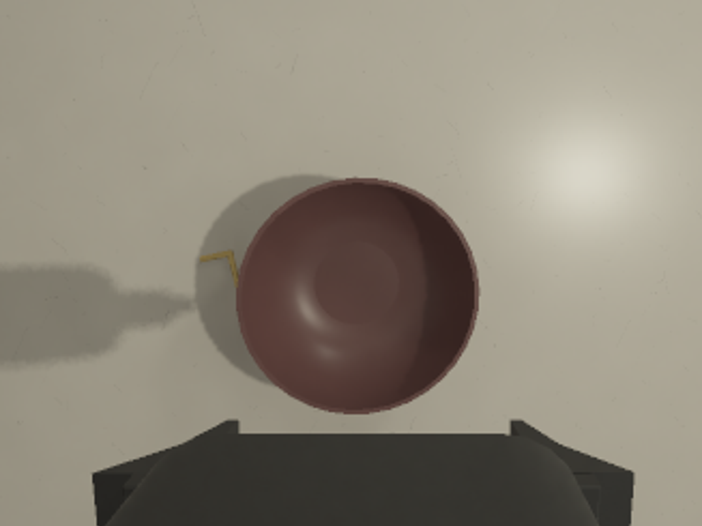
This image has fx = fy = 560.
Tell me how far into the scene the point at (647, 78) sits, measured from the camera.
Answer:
about 0.376m
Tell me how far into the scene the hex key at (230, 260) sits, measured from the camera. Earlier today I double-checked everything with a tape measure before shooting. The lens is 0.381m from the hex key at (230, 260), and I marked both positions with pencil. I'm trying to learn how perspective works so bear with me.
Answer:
0.381m
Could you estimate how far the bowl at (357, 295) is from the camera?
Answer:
about 0.389m
